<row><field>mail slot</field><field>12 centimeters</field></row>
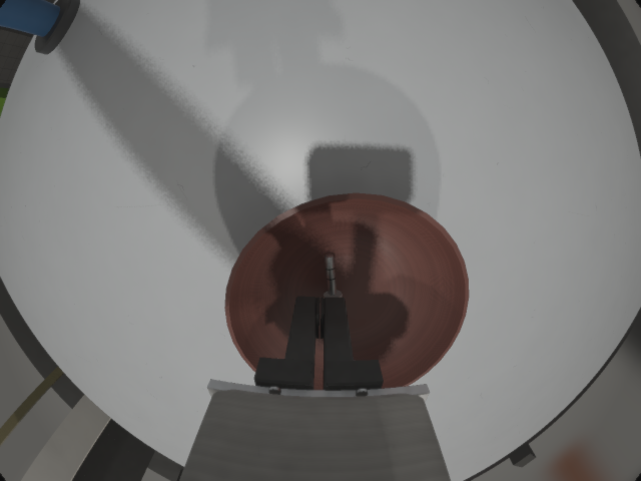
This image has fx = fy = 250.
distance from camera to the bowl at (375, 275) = 18 centimeters
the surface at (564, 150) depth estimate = 15 centimeters
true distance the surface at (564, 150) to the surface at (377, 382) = 27 centimeters
